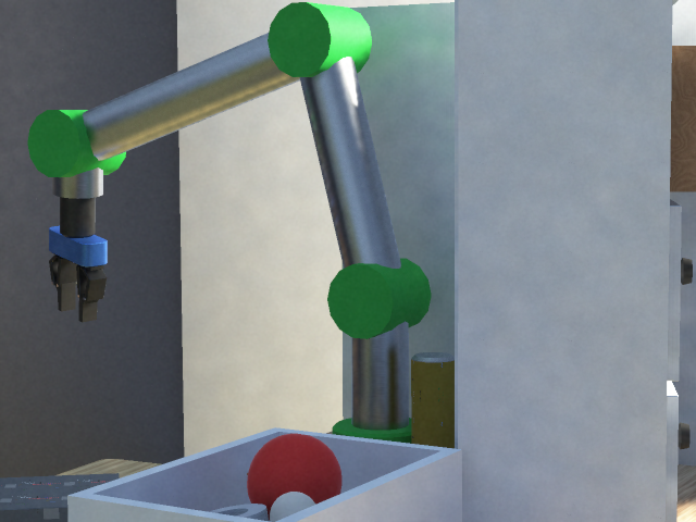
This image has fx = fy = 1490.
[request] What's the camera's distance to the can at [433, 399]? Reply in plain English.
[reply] In camera coordinates, the can at [433, 399] has a depth of 177.1cm.
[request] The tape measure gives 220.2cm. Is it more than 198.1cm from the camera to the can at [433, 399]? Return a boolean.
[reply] true
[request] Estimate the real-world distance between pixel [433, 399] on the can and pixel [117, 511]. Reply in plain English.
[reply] The segment joining pixel [433, 399] on the can and pixel [117, 511] has a length of 83.8cm.
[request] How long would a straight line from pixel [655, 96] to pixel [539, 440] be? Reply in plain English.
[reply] As the crow flies, pixel [655, 96] to pixel [539, 440] is 40cm.
